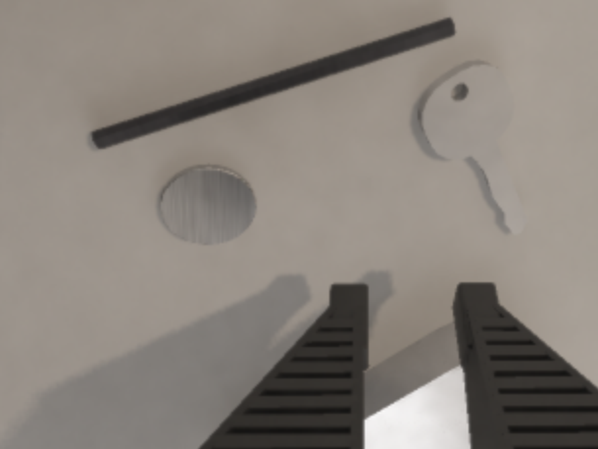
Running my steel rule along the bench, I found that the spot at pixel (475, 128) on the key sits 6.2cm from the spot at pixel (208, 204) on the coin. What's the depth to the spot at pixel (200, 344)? 14.1cm
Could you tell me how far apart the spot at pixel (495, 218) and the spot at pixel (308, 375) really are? 7.1cm
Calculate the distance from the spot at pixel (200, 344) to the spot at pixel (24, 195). 5.8cm
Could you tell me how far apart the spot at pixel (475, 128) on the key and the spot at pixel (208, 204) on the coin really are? 6.2cm
